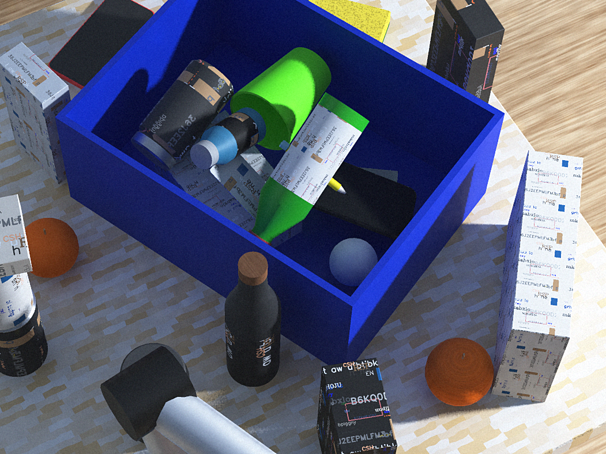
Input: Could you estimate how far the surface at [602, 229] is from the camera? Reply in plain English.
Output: 2.61 meters or so.
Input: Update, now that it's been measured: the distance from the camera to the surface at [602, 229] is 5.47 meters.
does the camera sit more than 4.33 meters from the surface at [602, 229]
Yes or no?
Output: yes
